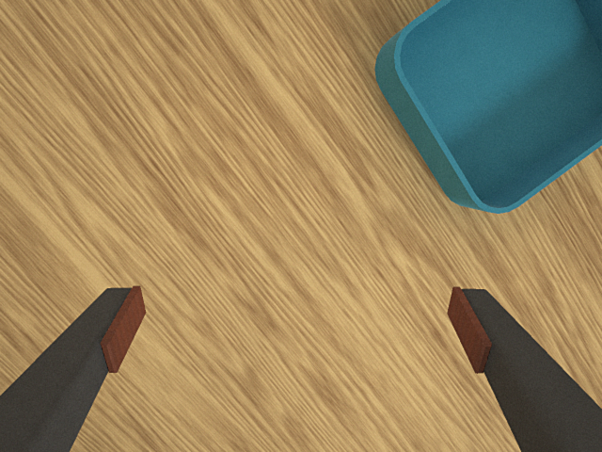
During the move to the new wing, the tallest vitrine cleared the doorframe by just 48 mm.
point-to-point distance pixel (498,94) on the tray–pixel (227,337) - 172 mm
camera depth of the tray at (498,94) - 196 mm
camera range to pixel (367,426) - 219 mm
